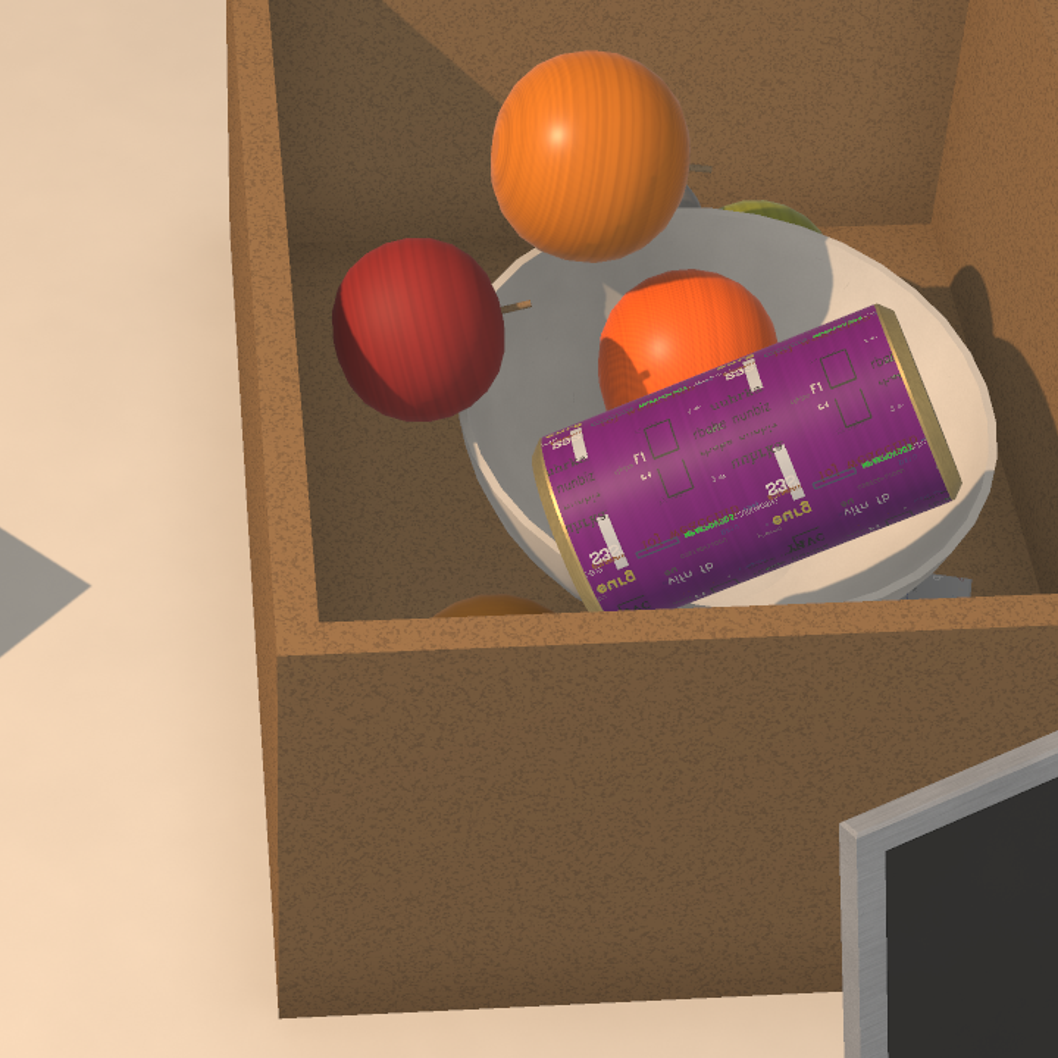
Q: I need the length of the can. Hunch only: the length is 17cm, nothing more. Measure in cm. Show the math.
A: Distance from the camera ≈ 102.3 cm
Endpoints: (557, 545), (928, 396)
Apparent span = √((928 - 557)² + (545 - 396)²) = 400 px
Focal length ≈ 3350 px
Actual span = distance from the camera × apparent span / focal length = 102.3 × 400 / 3350 = 12.2 cm
